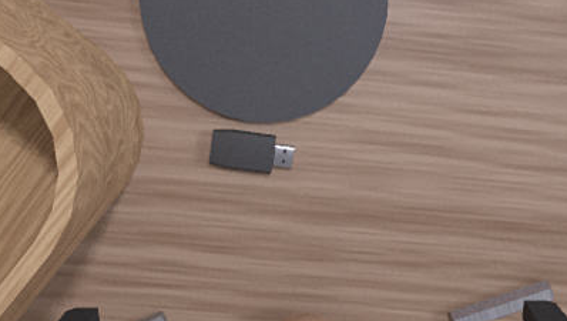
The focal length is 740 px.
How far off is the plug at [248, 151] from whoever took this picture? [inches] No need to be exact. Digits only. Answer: 10
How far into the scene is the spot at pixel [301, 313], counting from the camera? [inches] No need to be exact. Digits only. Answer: 11
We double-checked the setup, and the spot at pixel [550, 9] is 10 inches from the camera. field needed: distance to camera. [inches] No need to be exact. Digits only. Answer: 10
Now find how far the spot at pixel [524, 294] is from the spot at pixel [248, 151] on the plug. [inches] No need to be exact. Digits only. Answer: 4
